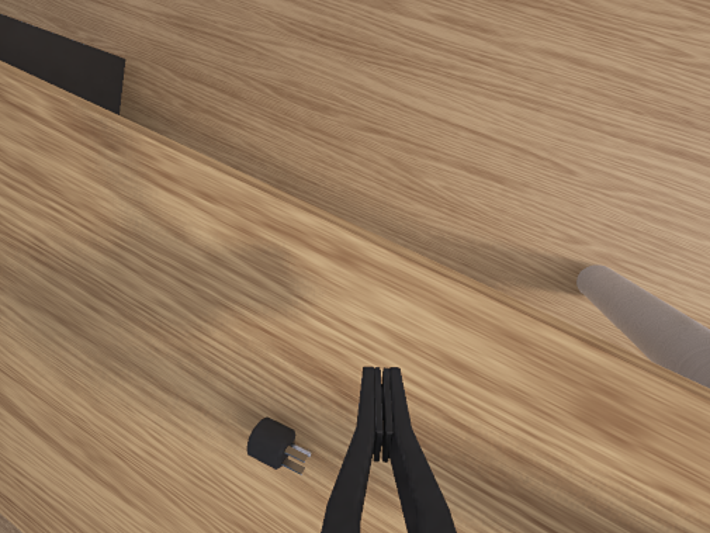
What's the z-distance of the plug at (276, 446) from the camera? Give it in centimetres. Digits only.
25.6
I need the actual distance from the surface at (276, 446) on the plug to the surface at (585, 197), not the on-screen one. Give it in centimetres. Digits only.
93.8
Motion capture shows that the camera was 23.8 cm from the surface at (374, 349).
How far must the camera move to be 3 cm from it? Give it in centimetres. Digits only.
20.8
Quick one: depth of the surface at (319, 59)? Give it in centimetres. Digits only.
98.6
